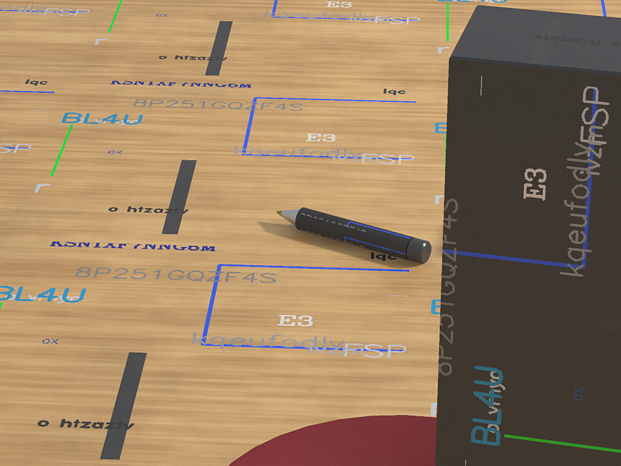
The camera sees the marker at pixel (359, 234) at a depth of 127.6 cm.
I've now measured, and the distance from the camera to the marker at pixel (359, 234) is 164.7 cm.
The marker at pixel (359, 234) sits 164.7 cm from the camera.
